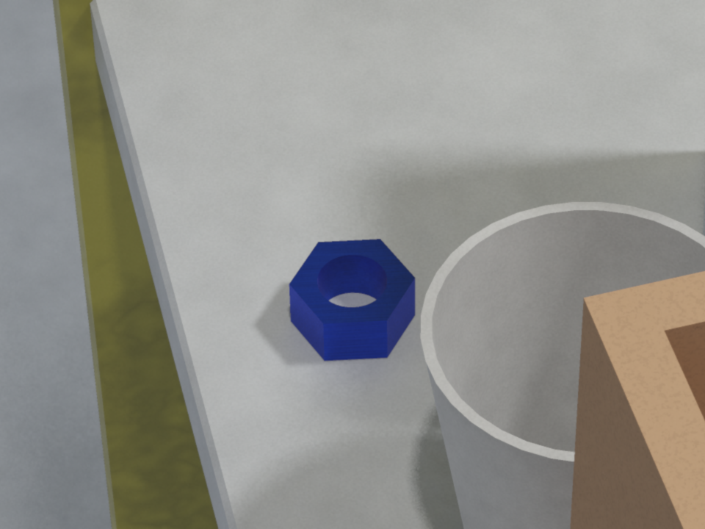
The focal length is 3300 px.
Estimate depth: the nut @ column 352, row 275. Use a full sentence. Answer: The depth at the nut @ column 352, row 275 is 979 mm.
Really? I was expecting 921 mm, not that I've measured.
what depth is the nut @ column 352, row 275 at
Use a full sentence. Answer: The depth of the nut @ column 352, row 275 is 979 mm.
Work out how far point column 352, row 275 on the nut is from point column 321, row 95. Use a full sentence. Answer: As the crow flies, point column 352, row 275 on the nut to point column 321, row 95 is 84 mm.
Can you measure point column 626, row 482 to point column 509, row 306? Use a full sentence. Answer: Measured point to point, point column 626, row 482 and point column 509, row 306 are 213 mm apart.
